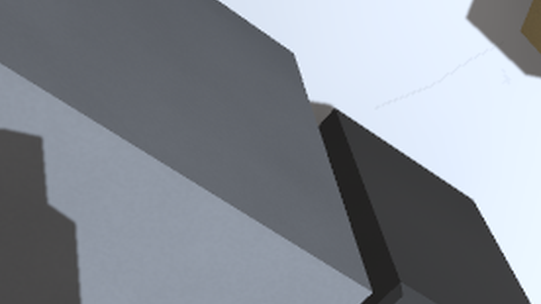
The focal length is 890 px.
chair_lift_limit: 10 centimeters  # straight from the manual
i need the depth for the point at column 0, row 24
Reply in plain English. The depth is 12 centimeters.
